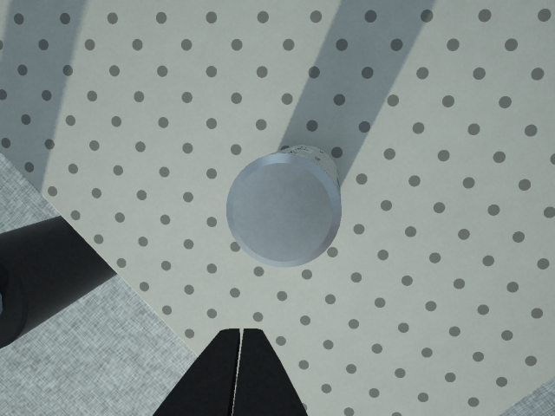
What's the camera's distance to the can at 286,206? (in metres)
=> Somewhere near 0.201 m.
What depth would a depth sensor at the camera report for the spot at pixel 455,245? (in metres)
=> About 0.327 m.
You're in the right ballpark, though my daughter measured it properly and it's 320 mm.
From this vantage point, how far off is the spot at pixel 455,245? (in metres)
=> That's given as 0.32 m.
